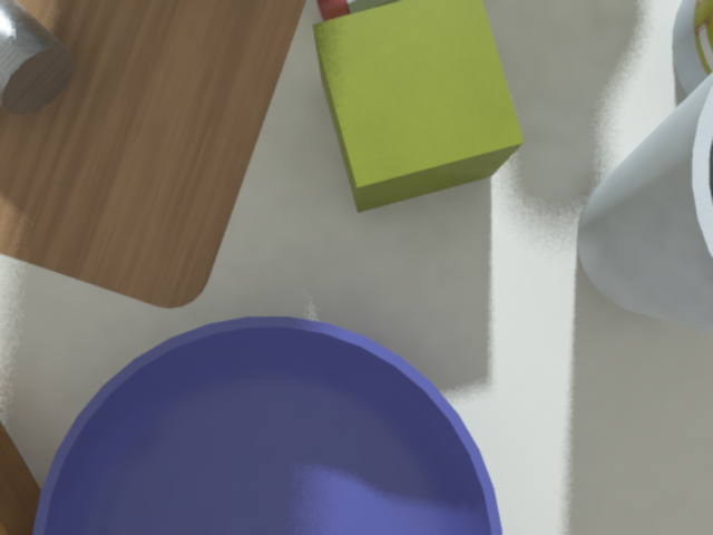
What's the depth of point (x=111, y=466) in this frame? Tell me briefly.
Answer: 0.205 m.
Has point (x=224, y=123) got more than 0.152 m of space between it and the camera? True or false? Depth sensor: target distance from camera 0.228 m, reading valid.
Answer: True
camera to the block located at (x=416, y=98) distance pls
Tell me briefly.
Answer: It's 0.183 m away.
